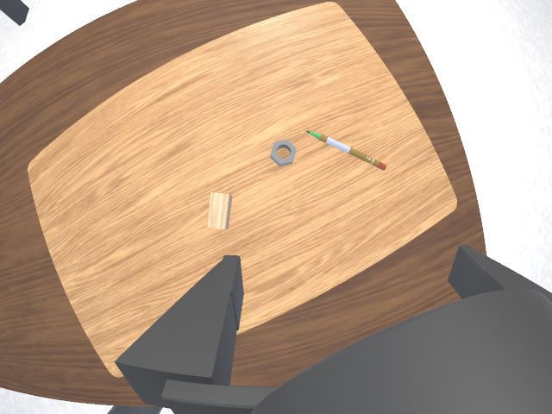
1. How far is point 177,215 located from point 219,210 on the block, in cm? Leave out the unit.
7.4
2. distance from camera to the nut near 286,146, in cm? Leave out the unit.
36.4
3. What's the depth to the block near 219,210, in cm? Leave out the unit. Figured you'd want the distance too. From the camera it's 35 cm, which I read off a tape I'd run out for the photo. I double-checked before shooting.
35
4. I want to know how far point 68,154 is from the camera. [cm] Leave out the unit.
37.5
